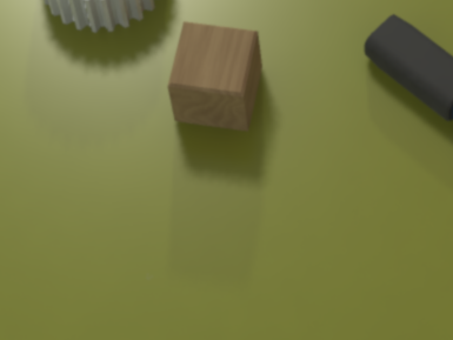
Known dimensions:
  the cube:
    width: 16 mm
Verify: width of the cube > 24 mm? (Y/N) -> N.
